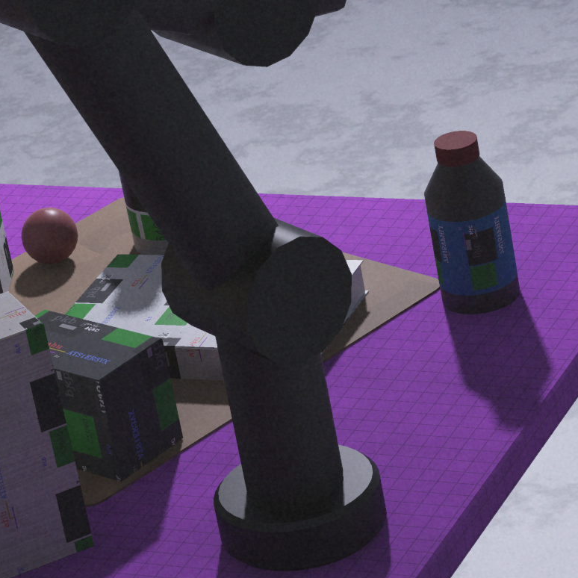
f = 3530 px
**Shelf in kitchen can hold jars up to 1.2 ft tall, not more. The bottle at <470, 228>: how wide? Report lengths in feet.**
The true width of the bottle at <470, 228> is 0.2 ft.

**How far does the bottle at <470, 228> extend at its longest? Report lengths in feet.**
The true length of the bottle at <470, 228>, not its pixel size, is 0.4 ft.

